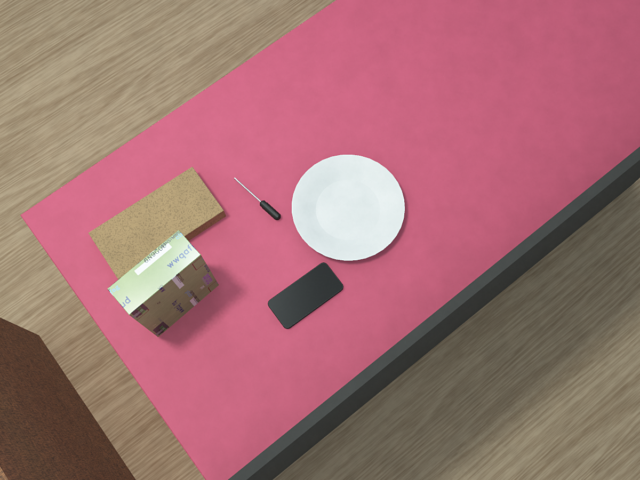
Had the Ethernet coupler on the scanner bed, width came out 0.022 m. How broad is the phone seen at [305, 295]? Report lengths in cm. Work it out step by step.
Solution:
Distance ≈ 146.1 cm
Edges: (295, 281), (315, 309)
Apparent size = √((315 − 295)² + (309 − 281)²) = 34 px
Focal length ≈ 710 px
Physical size = distance × apparent size / focal length = 146.1 × 34 / 710 = 7.0 cm
